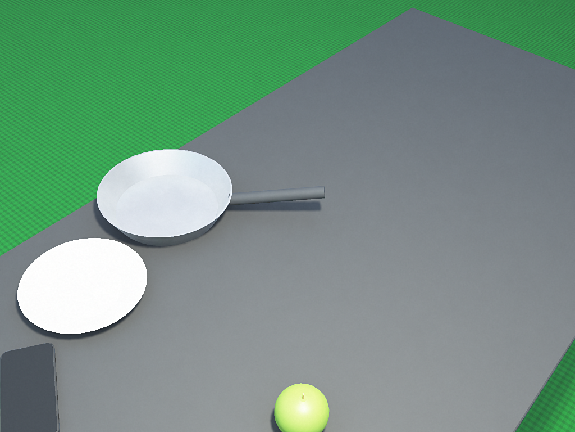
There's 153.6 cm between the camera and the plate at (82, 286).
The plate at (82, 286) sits 153.6 cm from the camera.
